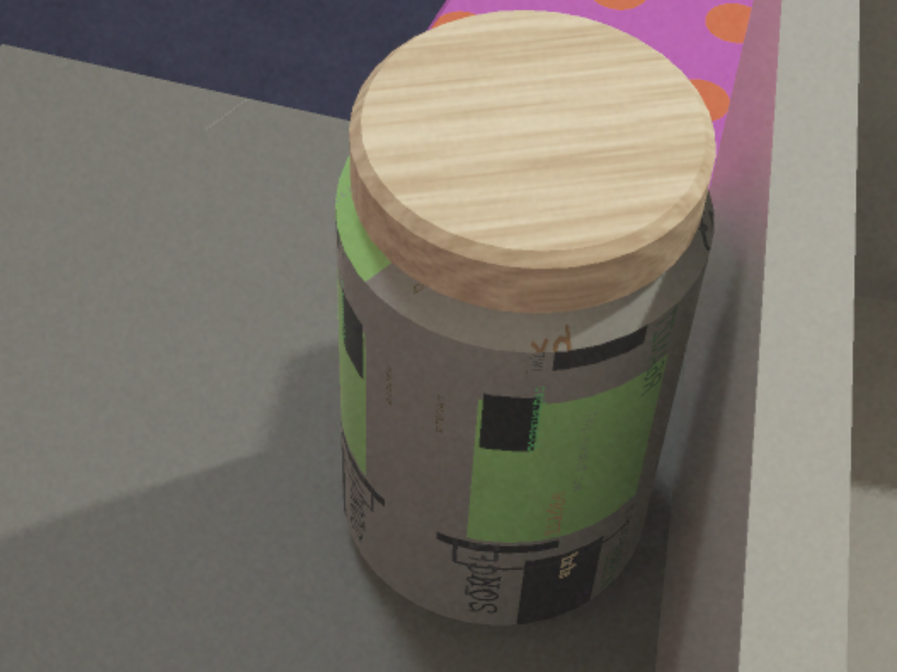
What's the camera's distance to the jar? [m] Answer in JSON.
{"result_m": 0.267}
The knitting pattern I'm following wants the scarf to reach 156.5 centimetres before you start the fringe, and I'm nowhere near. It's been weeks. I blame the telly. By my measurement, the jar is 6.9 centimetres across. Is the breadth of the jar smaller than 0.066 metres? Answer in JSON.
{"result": false}
